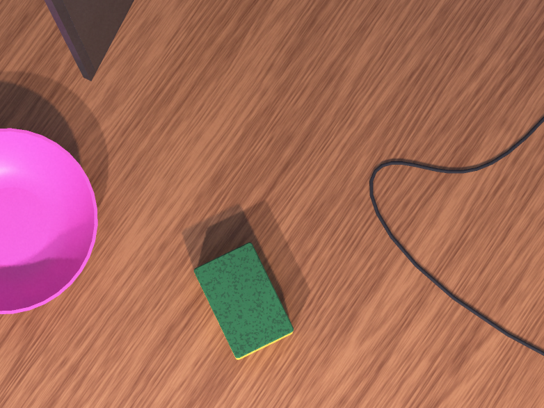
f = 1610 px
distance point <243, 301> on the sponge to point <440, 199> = 0.2 m.
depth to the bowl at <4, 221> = 1.5 m.
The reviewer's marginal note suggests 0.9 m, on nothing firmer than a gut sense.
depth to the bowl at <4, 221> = 1.5 m.
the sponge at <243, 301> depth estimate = 1.5 m.
